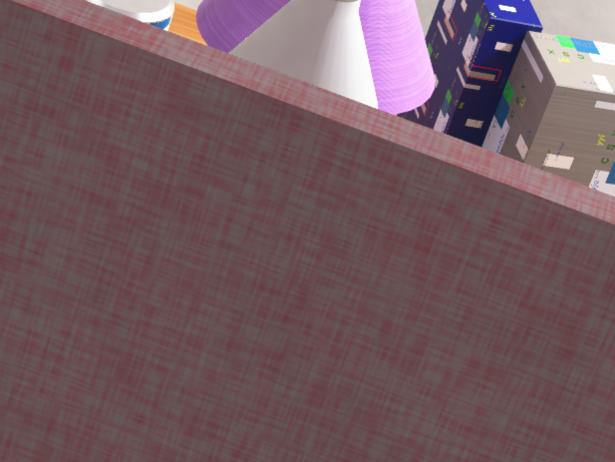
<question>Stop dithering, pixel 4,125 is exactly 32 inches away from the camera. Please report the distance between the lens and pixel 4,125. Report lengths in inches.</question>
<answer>32 inches</answer>
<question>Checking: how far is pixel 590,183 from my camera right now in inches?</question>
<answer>55.7 inches</answer>
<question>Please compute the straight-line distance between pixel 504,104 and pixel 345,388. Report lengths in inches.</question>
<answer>24.2 inches</answer>
